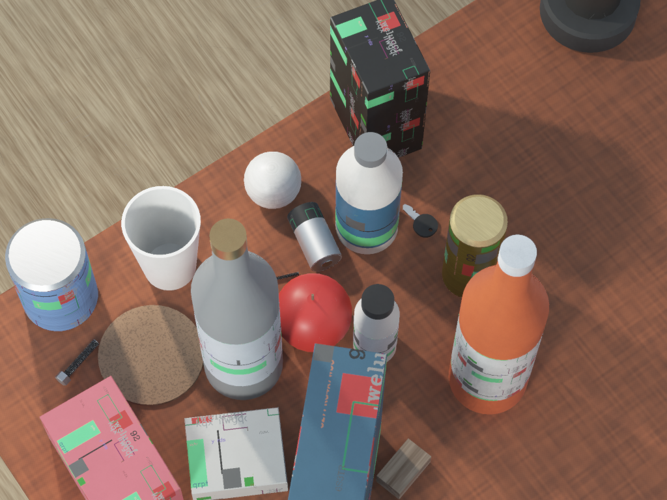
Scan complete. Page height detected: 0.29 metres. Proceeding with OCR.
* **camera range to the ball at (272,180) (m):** 1.77
